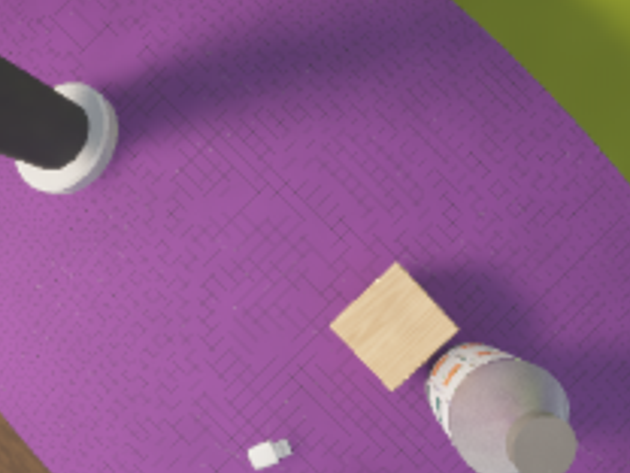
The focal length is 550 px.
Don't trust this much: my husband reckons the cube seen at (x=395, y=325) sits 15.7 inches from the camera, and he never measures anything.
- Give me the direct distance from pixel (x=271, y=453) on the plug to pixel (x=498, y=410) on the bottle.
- 7.9 inches.
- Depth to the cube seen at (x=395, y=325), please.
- 13.1 inches.
